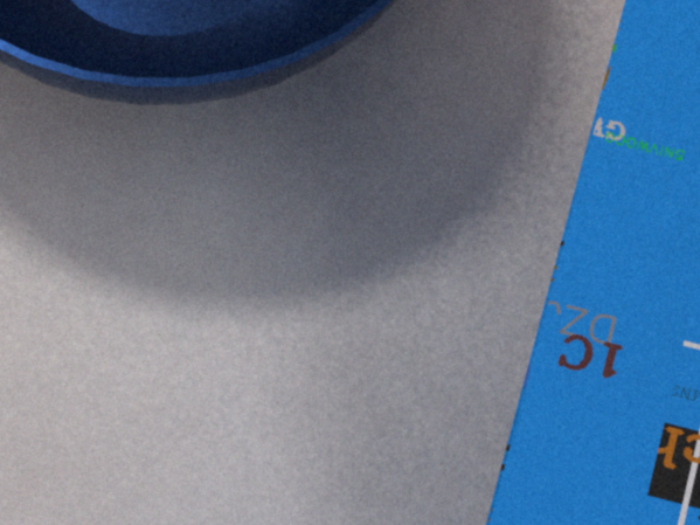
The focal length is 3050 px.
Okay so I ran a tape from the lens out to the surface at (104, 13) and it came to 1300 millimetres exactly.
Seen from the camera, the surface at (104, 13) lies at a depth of 1300 millimetres.
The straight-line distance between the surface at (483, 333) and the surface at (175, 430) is 132 millimetres.
